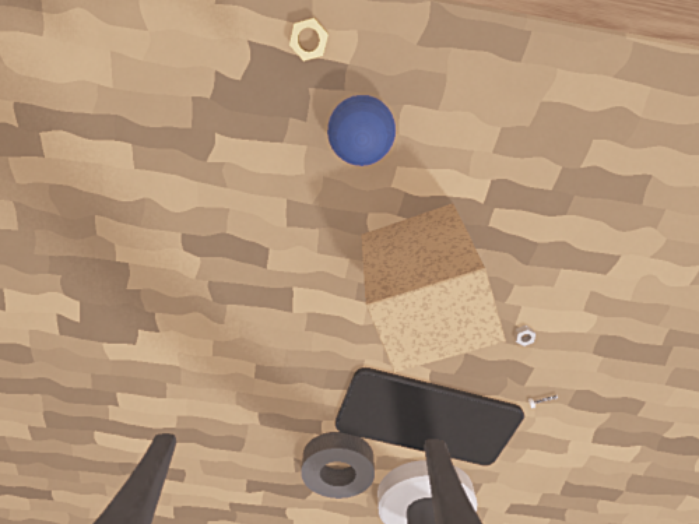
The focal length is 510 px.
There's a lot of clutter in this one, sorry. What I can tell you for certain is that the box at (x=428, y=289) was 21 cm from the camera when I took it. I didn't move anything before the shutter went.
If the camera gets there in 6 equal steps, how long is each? 3.5 cm.
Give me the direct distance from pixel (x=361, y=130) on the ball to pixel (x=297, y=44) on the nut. ~4.9 cm.
